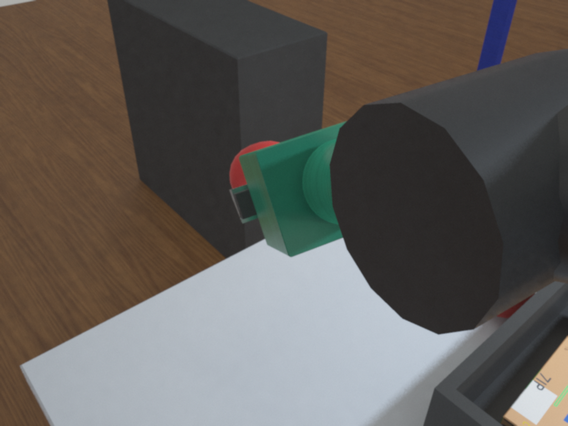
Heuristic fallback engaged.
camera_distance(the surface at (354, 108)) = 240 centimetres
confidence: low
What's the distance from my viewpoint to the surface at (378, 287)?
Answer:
17 centimetres.
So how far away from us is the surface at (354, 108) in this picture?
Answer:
275.4 centimetres.
